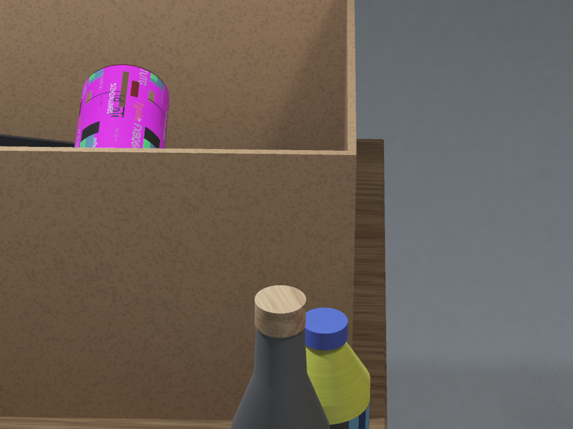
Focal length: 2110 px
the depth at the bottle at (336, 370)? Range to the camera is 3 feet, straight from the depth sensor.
That's 3 feet.

